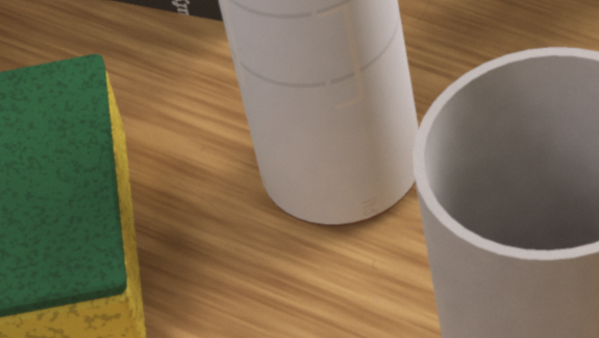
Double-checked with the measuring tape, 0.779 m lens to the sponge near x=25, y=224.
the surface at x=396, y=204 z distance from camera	0.814 m
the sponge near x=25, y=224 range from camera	0.779 m
